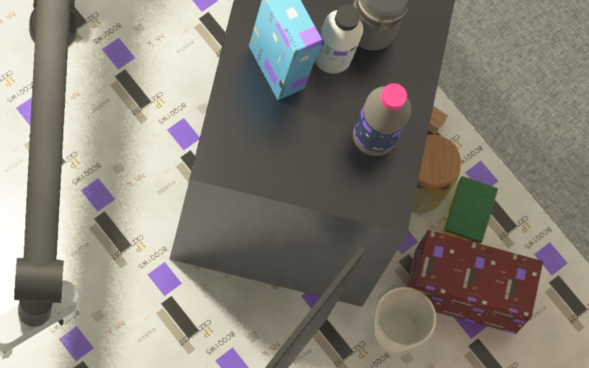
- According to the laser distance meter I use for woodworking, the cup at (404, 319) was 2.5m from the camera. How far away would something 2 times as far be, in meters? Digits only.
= 5
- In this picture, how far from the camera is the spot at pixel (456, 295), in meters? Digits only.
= 2.4
